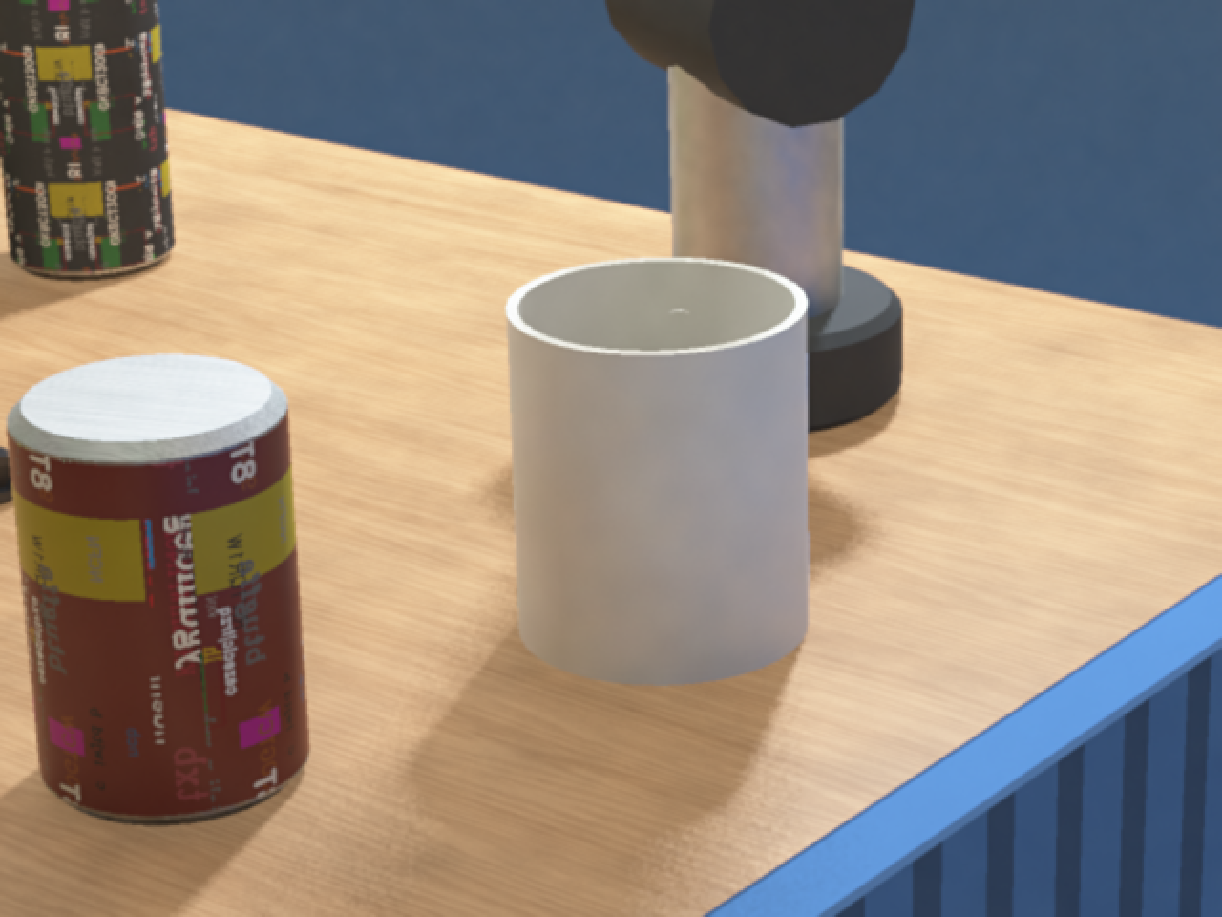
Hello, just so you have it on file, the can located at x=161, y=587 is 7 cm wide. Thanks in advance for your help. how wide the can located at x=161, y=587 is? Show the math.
Actual span = 7.0 cm, as given
No estimate is needed, so the answer is 7.0 cm.
